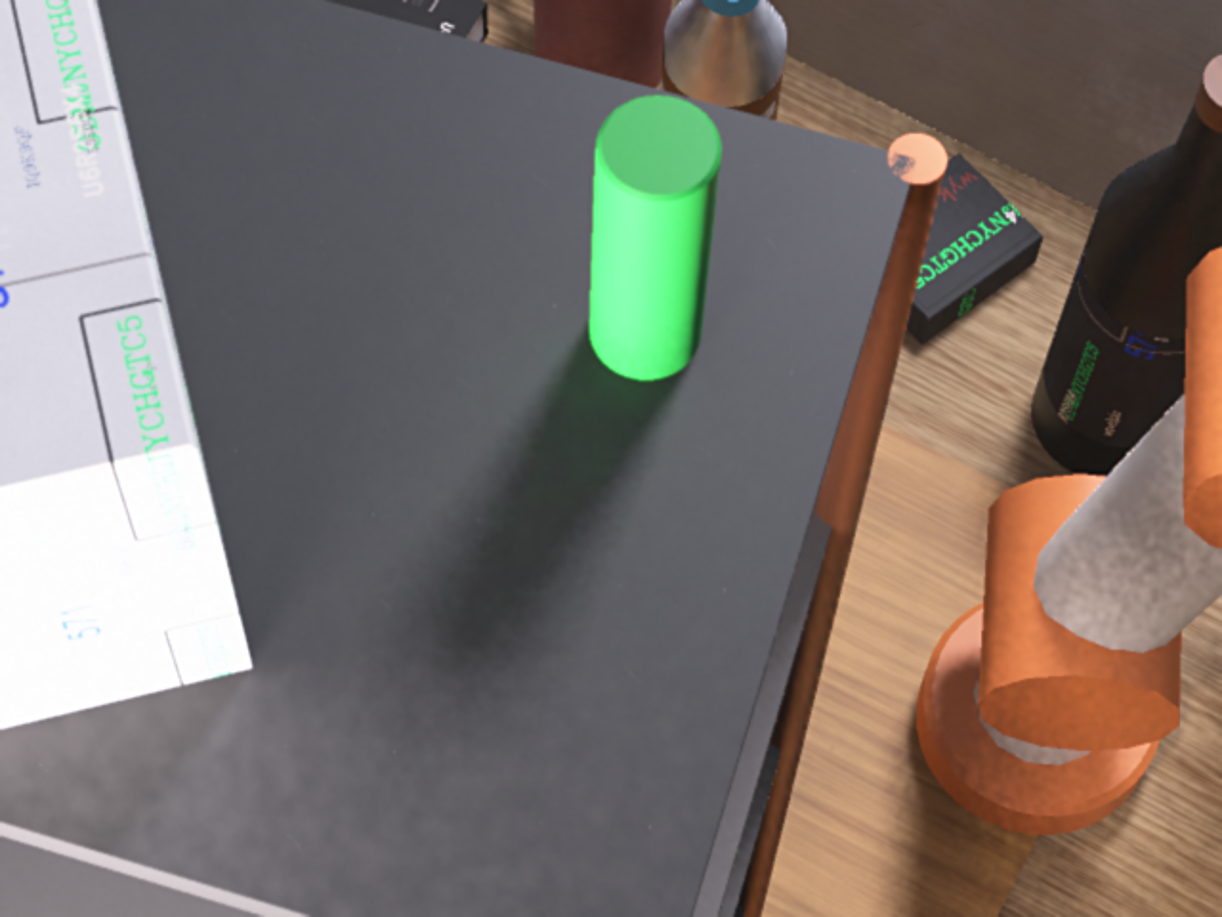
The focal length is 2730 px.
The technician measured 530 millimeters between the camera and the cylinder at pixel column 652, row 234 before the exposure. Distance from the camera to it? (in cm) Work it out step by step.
Depth = 53.0 cm, as given
There's nothing to calculate: the depth is 53.0 cm.
